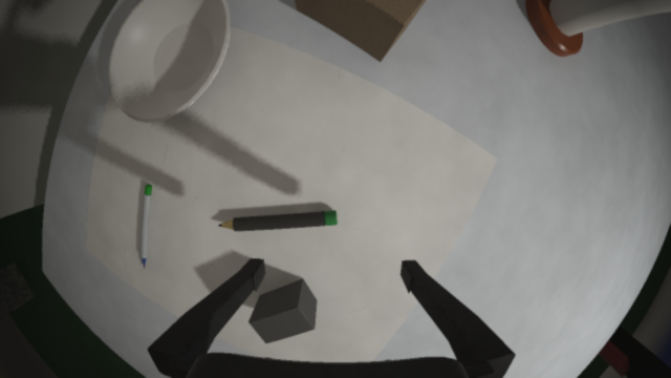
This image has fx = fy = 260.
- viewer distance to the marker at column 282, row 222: 20.9 centimetres.
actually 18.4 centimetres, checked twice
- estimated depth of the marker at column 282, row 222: 18.4 centimetres.
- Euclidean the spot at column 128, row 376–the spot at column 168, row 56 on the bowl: 200.3 centimetres.
